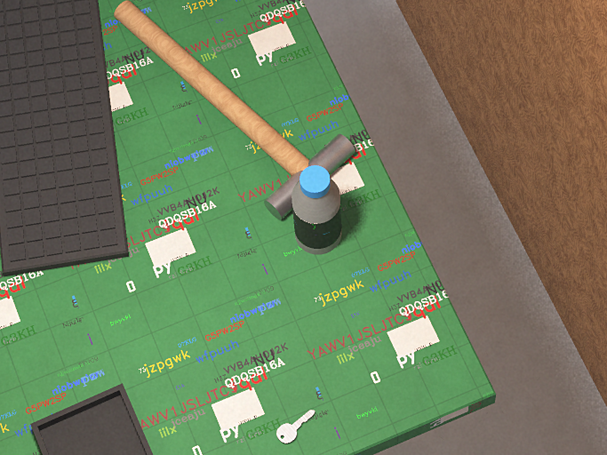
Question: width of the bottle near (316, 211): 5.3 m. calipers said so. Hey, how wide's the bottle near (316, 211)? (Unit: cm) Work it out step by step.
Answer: 5.3 m can't be right, so I'll go by the picture.
Distance ≈ 187.8 cm
Endpoints: (293, 211), (340, 208)
Apparent size = √((340 − 293)² + (211 − 208)²) = 47 px
Focal length ≈ 1870 px
Real size = distance × apparent size ÷ focal length = 187.8 × 47 ÷ 1870 = 4.7 cm
